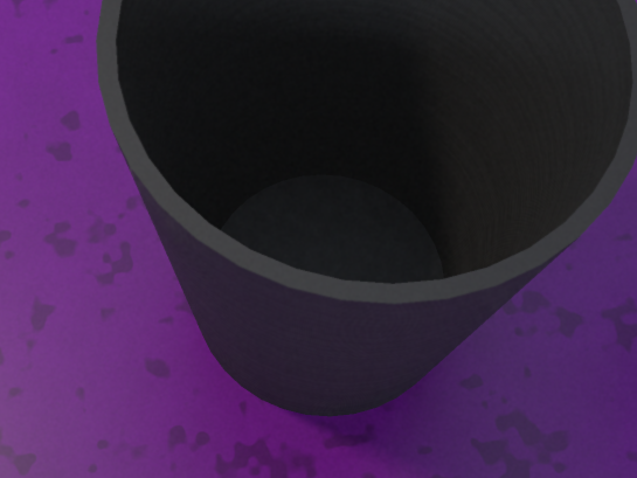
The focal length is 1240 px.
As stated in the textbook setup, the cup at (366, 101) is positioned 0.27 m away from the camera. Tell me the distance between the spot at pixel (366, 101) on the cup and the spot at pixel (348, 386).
0.066 m
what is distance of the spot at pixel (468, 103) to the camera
0.253 m
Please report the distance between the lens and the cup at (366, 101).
0.27 m
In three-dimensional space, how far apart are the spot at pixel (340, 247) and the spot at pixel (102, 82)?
0.112 m
